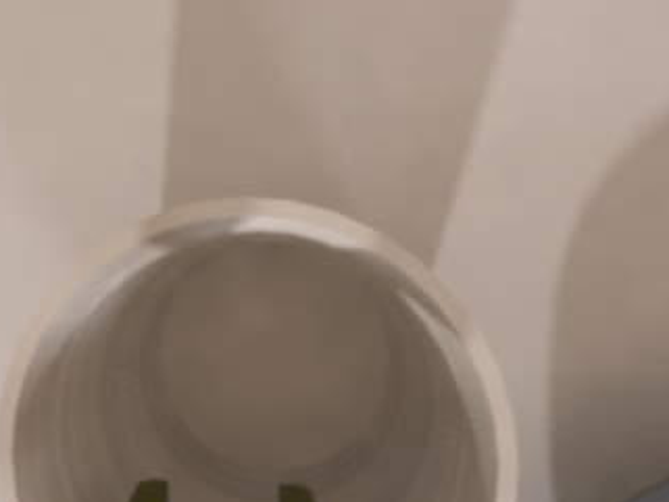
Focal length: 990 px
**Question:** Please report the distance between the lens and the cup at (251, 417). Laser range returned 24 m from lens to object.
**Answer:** That 24 m doesn't fit this picture. I'd estimate 23.9 centimeters.

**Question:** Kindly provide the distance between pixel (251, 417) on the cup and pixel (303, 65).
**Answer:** 8.4 centimeters

